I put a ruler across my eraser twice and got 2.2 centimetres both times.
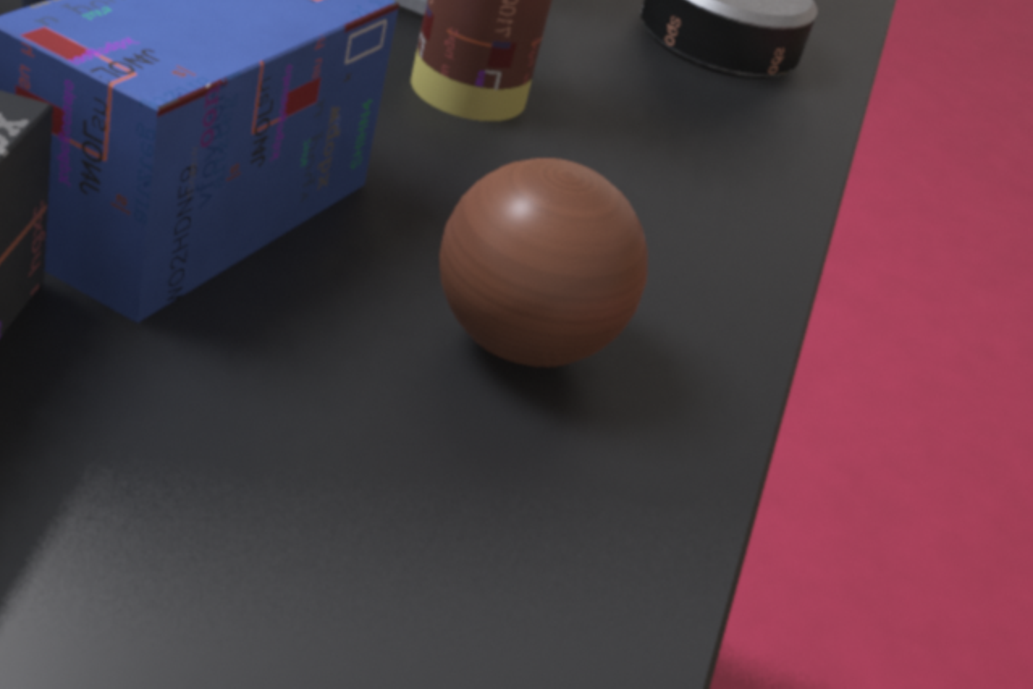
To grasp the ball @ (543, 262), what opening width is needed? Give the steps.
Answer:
Distance ≈ 44.8 cm
Endpoints: (440, 262), (647, 262)
Apparent span = 647 − 440 = 207 px
Focal length ≈ 1440 px
Physical span = distance × apparent span / focal length = 44.8 × 207 / 1440 = 6.4 cm
